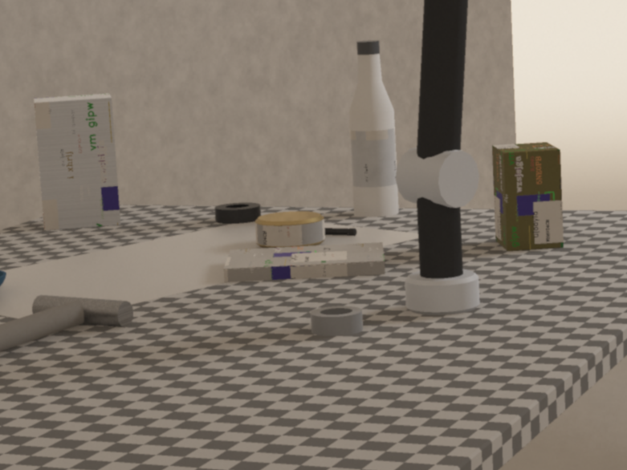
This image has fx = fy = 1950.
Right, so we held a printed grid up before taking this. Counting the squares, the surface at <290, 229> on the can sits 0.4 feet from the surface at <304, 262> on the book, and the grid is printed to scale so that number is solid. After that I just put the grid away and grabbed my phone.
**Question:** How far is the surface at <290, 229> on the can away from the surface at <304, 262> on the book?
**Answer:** 0.4 feet

